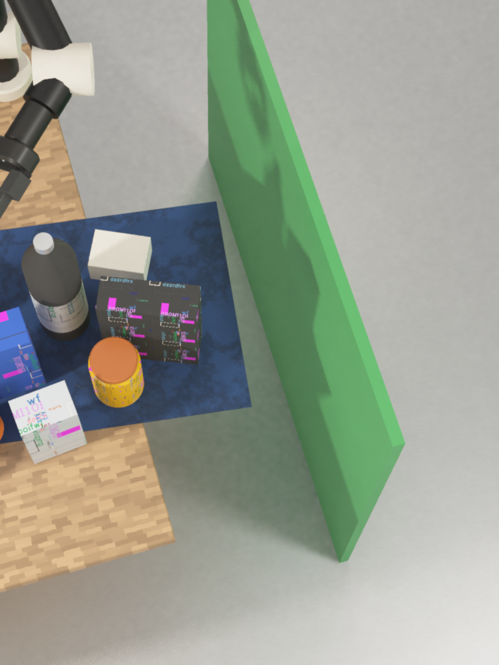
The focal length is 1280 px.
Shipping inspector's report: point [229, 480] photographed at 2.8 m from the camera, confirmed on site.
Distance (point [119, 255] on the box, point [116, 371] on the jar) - 0.25 m
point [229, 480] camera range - 2.8 m
